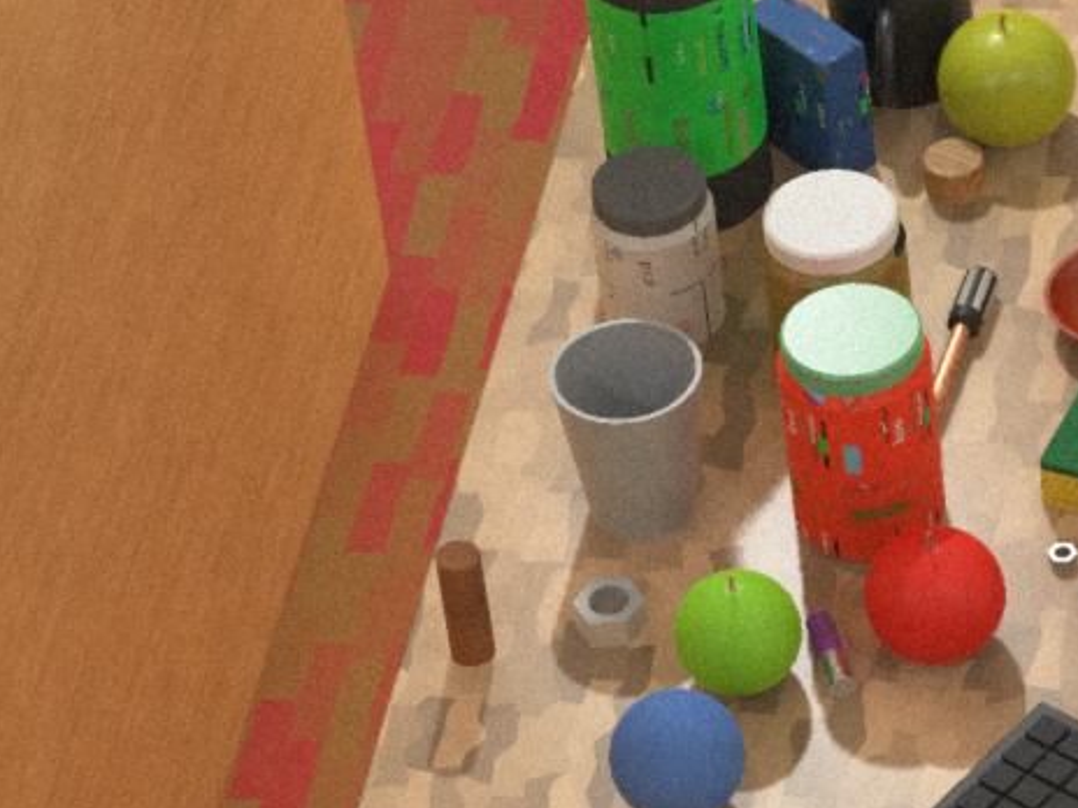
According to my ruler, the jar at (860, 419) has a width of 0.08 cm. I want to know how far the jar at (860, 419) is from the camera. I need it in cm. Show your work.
0.08 cm can't be right, so I'll go by the picture.
Physical span ≈ 7.5 cm
Opposite edges: (786, 429), (936, 412)
Apparent span = √((936 − 786)² + (429 − 412)²) = 151 px
Focal length ≈ 6830 px
Depth = focal length × physical span ÷ apparent span = 6830 × 7.5 ÷ 151 = 339.2 cm
